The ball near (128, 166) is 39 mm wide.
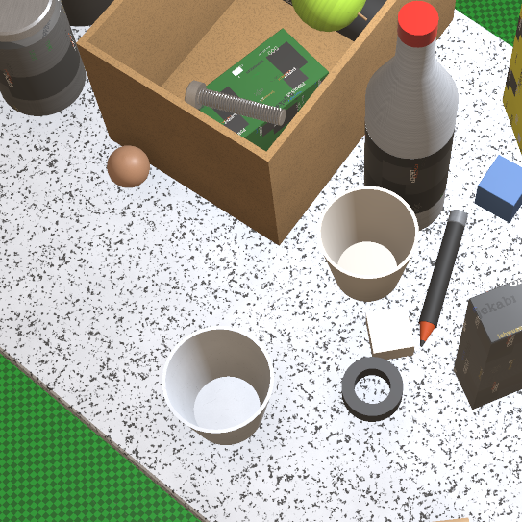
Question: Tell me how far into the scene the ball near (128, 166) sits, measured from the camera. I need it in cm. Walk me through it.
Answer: True span ≈ 3.9 cm, as given
Edges: (110, 175), (146, 157)
Span in the image = √((146 − 110)² + (175 − 157)²) = 40 px
Focal length ≈ 1320 px
Depth = focal length × true span ÷ span in the image = 1320 × 3.9 ÷ 40 = 128.7 cm
